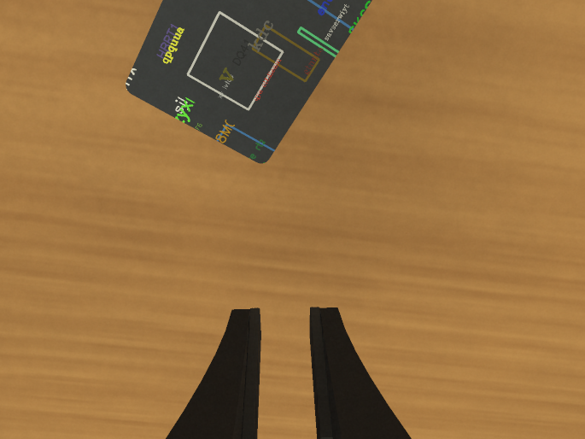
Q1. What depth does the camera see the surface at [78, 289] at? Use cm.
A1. 20.9

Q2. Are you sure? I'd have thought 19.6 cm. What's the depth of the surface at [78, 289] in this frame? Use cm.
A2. 20.9

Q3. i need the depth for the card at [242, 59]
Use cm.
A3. 16

